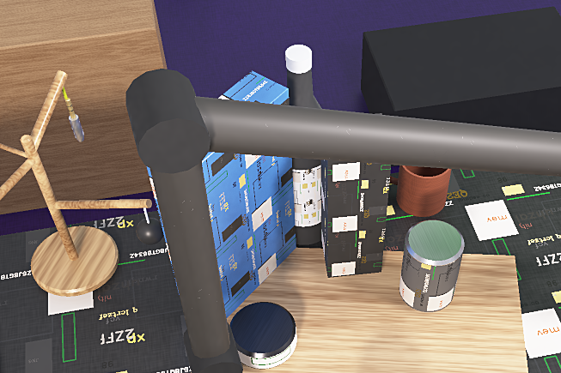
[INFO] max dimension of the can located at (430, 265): 12.3 cm
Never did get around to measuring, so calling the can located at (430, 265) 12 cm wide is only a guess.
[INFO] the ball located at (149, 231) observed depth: 98.4 cm
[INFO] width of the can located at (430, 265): 7.1 cm
